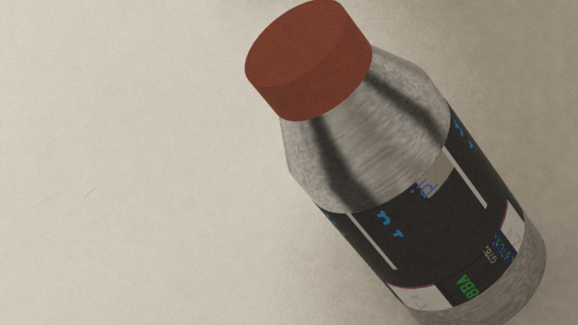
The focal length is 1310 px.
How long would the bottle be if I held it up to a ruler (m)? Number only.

0.108

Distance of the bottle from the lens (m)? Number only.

0.331

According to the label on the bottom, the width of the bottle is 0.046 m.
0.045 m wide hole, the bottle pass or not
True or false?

false

